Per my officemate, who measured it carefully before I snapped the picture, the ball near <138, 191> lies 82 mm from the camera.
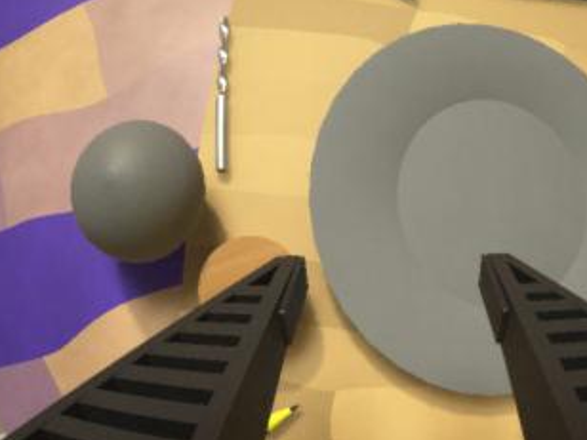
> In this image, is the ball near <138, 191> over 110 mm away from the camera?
Nope.
